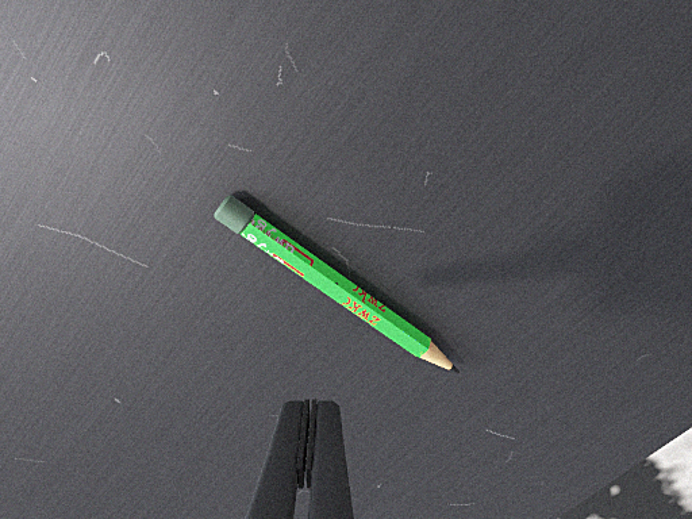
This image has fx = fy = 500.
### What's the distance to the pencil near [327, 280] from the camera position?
The camera is separated from the pencil near [327, 280] by 17.2 cm.

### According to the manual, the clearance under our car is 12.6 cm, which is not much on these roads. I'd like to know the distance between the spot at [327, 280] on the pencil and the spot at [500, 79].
The segment joining the spot at [327, 280] on the pencil and the spot at [500, 79] has a length of 8.4 cm.

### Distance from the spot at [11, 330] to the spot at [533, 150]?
Straight-line distance, the spot at [533, 150] to the spot at [11, 330]: 20 cm.

